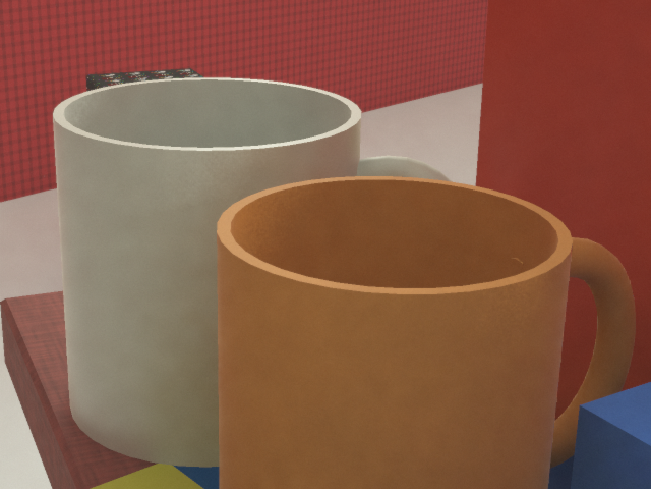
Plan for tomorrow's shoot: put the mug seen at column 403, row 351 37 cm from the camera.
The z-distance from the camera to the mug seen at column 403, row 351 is 22.7 cm.
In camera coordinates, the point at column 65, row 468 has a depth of 34.4 cm.
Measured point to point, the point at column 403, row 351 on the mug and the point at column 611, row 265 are 8.7 cm apart.
